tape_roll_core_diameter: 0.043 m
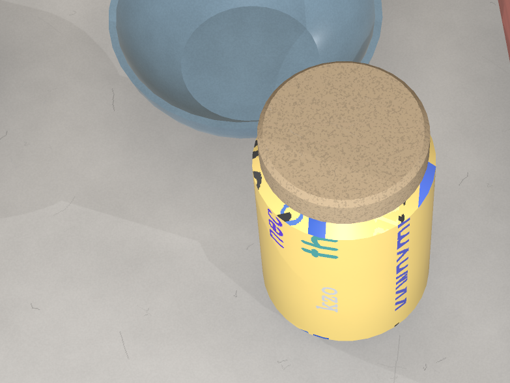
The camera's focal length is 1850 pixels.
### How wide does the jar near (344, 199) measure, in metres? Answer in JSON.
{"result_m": 0.064}

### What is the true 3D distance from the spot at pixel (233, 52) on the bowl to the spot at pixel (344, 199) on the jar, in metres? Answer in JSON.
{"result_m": 0.174}

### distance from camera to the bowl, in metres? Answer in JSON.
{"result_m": 0.783}

